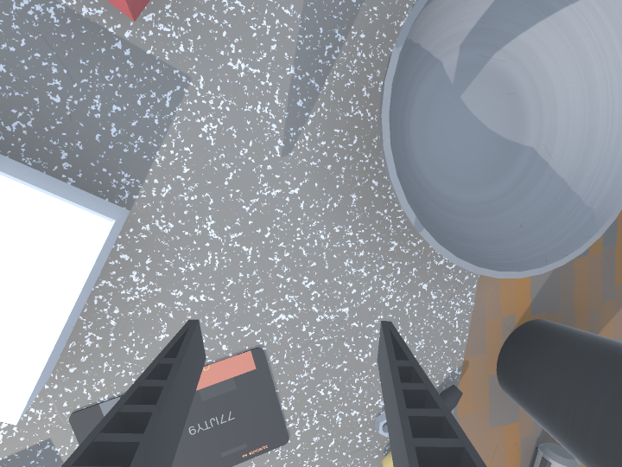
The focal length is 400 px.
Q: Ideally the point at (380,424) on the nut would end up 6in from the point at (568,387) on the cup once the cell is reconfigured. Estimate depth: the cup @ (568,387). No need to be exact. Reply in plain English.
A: 7in from the camera.
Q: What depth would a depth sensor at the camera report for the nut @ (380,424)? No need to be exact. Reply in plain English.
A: Depth: 8in.
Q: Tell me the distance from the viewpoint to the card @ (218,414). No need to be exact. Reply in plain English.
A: Maybe 7in.
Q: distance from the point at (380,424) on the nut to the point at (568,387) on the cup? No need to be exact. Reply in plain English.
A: 4in or so.
